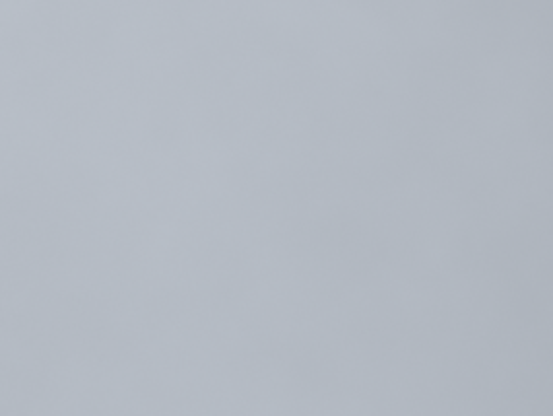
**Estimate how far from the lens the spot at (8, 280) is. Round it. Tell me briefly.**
Depth: 18 centimetres.

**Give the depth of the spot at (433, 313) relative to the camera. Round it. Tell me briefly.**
Looks like 19 centimetres.

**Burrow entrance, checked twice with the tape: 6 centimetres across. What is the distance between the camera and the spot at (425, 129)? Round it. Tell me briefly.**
19 centimetres or so.

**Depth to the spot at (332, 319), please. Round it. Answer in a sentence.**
That's 19 centimetres.

